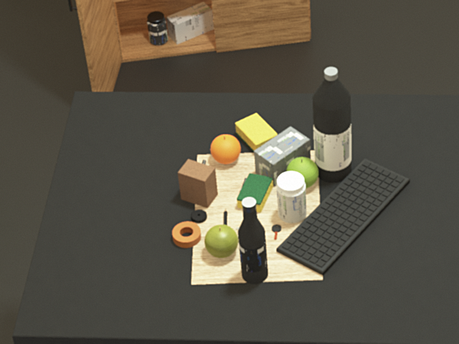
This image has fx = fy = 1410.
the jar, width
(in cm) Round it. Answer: 7
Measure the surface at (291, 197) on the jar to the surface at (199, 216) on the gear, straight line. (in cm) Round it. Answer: 23
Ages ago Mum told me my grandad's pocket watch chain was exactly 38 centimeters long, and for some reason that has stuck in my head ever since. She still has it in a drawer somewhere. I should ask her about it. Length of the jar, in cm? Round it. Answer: 12
